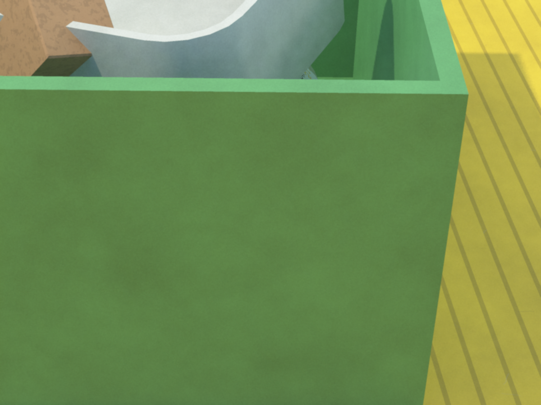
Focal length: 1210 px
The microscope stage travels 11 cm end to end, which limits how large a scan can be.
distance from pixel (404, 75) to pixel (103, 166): 16 cm.
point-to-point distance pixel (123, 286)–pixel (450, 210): 14 cm.
